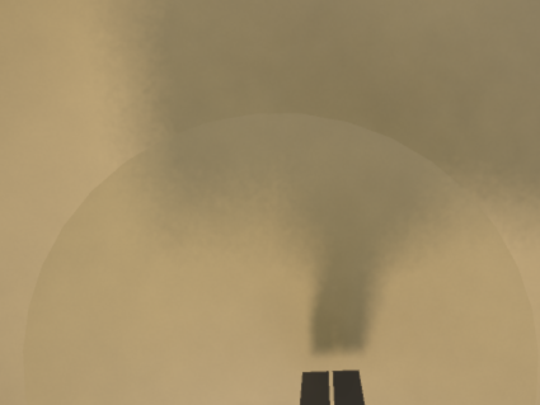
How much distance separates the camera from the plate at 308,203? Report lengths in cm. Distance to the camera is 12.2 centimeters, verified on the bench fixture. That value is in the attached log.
12.2 centimetres
